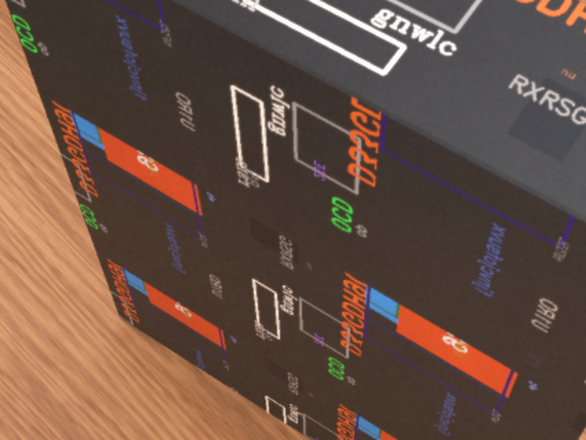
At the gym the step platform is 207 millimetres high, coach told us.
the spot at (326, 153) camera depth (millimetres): 305
